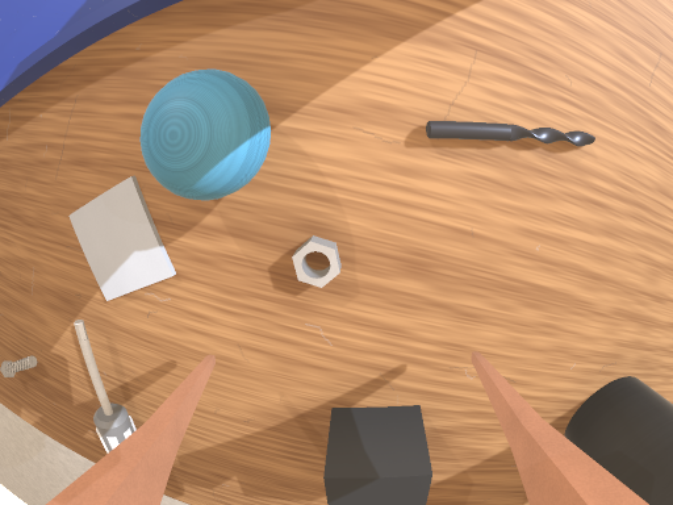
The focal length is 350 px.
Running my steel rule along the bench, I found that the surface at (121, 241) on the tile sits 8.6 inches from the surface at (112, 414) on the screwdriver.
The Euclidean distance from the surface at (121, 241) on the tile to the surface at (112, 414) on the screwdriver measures 8.6 inches.
